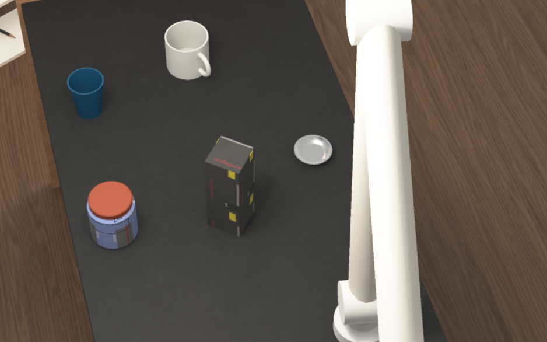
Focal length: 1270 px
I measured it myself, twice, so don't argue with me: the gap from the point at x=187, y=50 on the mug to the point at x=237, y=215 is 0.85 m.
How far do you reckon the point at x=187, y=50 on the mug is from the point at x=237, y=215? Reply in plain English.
Going straight from the point at x=187, y=50 on the mug to the point at x=237, y=215 covers 0.85 m.
